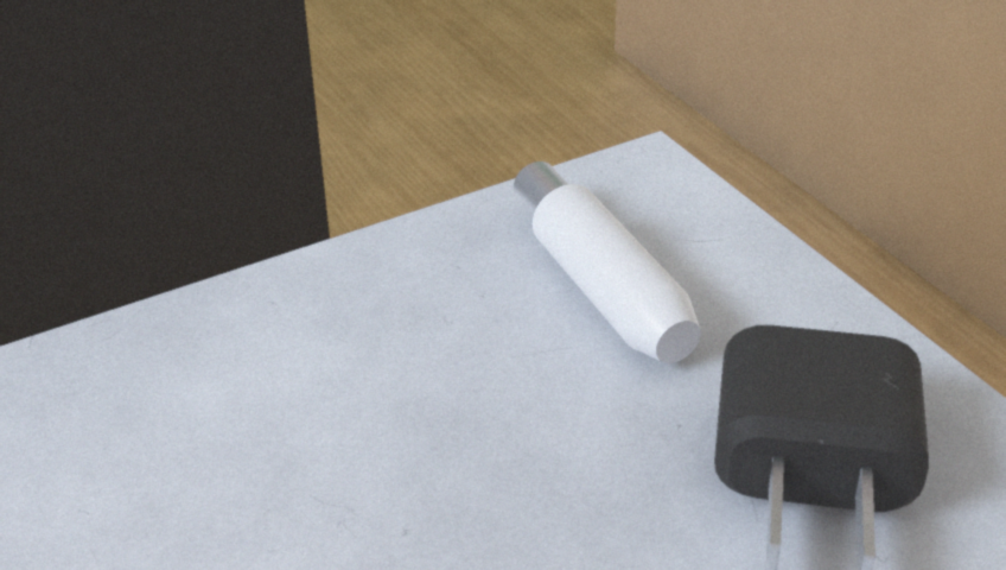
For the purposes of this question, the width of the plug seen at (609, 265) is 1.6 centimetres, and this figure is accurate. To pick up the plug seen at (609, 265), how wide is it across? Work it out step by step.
Real span ≈ 1.6 cm (as stated)
No estimate is needed, so the answer is 1.6 cm.
